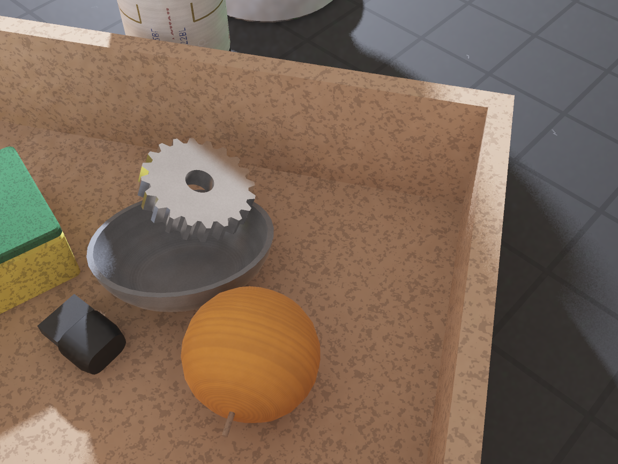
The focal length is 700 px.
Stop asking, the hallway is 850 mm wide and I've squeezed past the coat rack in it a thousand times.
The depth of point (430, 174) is 384 mm.
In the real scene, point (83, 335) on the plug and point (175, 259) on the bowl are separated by 63 mm, point to point.
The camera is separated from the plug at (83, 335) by 325 mm.
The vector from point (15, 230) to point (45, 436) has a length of 97 mm.
